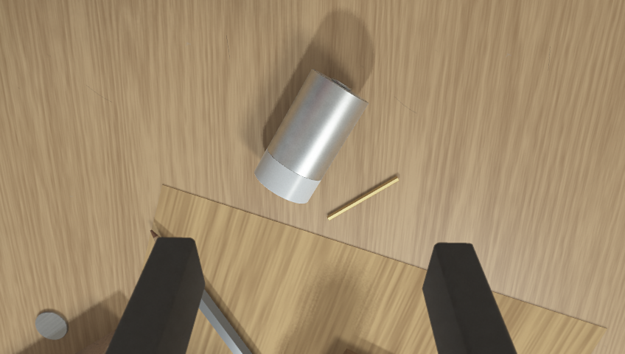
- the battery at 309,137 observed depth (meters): 0.189
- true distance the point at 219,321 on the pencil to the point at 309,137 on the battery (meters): 0.135
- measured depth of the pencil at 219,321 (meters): 0.247
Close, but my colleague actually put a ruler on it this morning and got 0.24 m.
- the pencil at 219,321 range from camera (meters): 0.24
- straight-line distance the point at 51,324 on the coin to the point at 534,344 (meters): 0.305
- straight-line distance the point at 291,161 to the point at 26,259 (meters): 0.183
